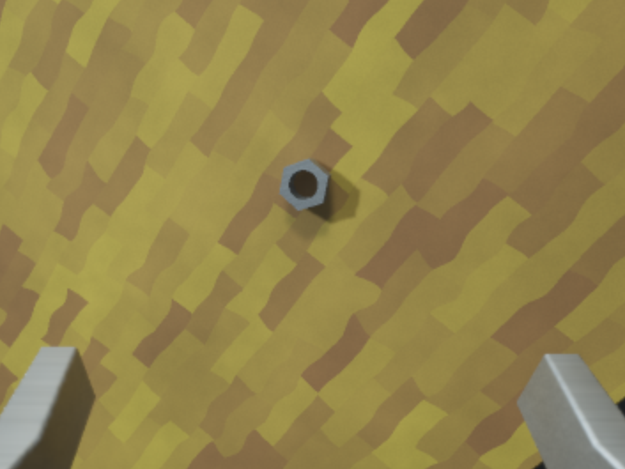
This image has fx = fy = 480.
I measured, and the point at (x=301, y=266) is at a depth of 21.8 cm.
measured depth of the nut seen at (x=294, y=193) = 20.7 cm
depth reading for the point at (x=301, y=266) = 21.8 cm
